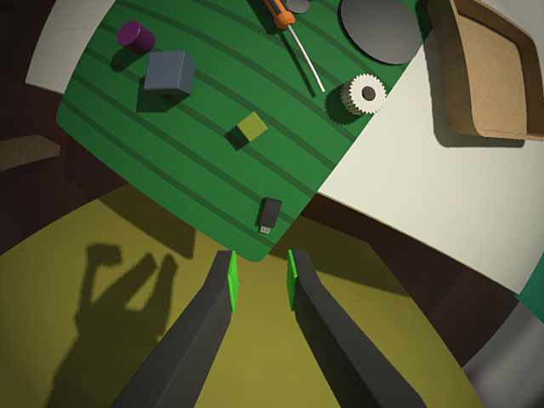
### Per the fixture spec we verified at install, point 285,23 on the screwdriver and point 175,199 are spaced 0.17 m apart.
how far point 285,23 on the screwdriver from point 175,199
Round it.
I'll go with the given 0.17 m.

